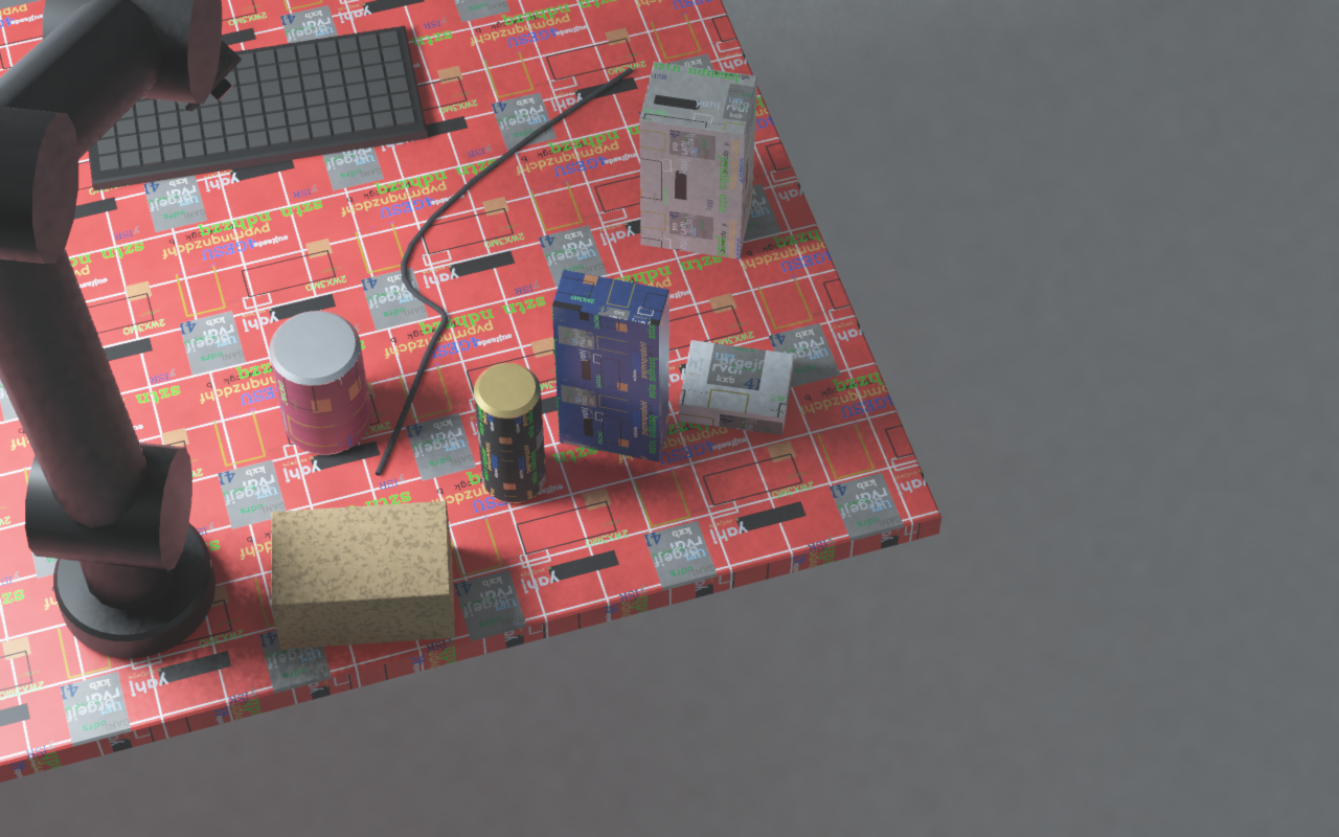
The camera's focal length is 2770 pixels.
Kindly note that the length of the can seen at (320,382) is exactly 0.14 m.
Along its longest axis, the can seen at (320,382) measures 0.14 m.
